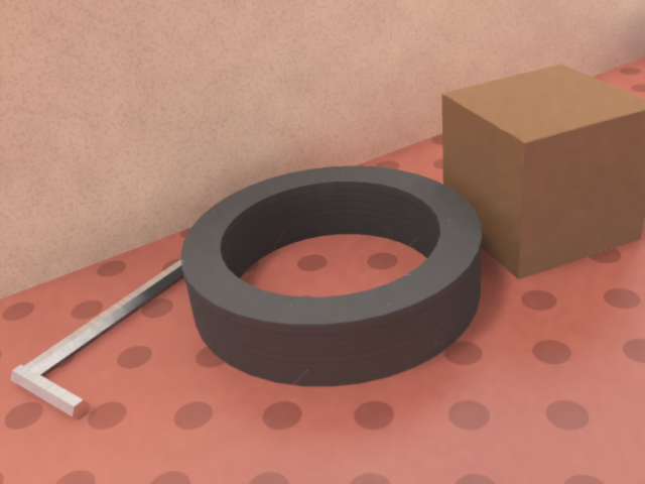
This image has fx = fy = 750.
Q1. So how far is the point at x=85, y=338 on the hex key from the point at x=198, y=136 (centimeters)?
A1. Roughly 9.6 centimeters.

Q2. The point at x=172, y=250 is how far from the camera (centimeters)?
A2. Roughly 30.7 centimeters.

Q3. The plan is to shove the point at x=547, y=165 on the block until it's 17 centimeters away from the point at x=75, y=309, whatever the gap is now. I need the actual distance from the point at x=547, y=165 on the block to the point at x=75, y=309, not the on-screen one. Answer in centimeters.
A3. Roughly 17.5 centimeters.

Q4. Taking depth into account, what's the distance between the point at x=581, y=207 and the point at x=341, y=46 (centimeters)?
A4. Roughly 12.7 centimeters.

